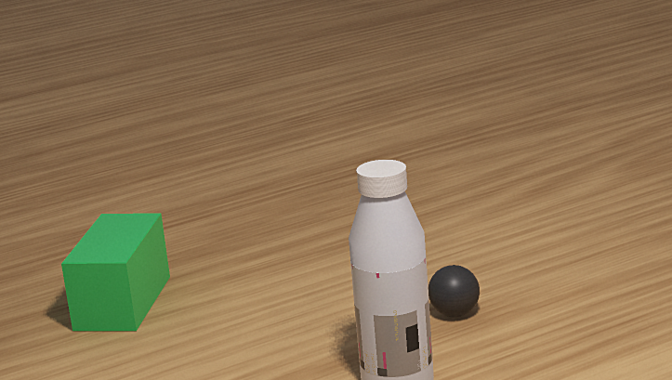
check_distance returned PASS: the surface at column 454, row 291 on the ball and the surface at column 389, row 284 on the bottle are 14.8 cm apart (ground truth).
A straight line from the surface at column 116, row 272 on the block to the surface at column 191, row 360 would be 10.9 cm long.
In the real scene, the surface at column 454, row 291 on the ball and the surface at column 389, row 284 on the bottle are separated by 14.8 cm, point to point.
